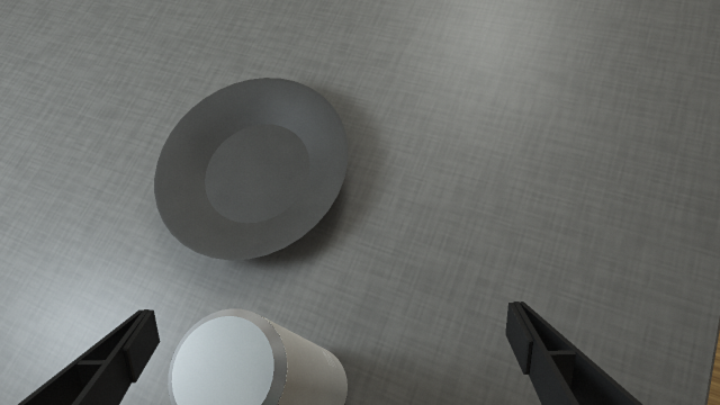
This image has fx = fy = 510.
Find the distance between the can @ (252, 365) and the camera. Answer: Around 209 millimetres
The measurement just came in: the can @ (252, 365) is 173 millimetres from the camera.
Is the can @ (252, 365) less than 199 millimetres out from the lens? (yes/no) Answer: Yes
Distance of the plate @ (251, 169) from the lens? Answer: Around 333 millimetres
